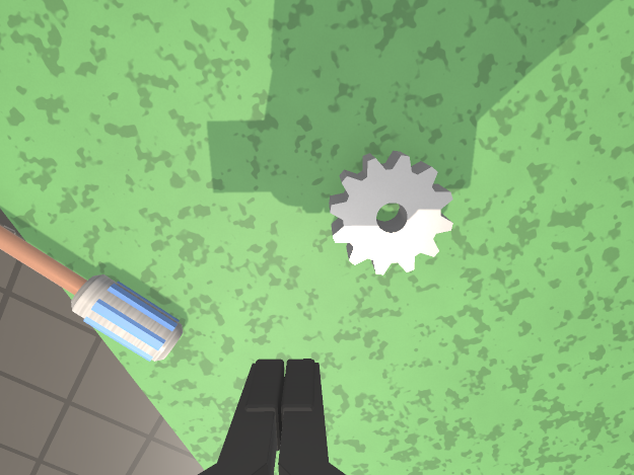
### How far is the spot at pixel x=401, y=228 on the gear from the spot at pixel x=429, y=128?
5 centimeters

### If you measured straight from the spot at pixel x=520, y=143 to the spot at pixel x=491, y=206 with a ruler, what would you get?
3 centimeters

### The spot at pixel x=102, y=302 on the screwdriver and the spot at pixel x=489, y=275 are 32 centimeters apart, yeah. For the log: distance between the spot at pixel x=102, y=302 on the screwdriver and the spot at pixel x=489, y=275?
32 centimeters

